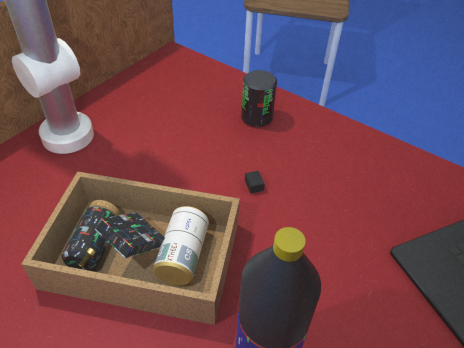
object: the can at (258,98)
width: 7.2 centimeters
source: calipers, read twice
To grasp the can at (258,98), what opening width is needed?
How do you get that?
Physical size ~ 7.2 cm (as stated)
So the width is 7.2 cm.
